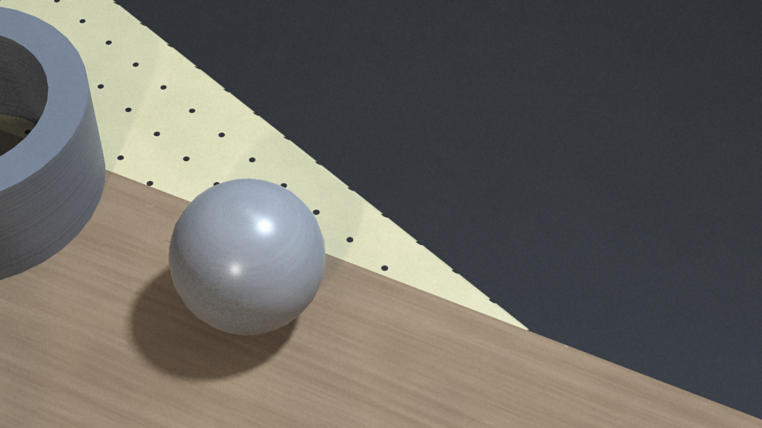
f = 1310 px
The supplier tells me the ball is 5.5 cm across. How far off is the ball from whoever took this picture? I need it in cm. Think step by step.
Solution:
Real size = 5.5 cm (your figure)
Edge pixels: (169, 260), (325, 253)
Apparent size = sqrt((325 - 169)**2 + (260 - 253)**2) = 156 px
Depth = focal length * real size / apparent size = 1310 * 5.5 / 156 = 46.2 cm
